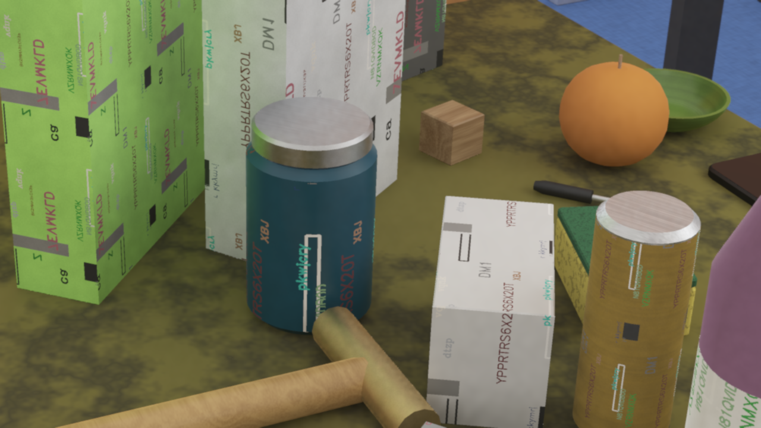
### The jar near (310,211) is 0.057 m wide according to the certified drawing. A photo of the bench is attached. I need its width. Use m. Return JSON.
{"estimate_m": 0.057}

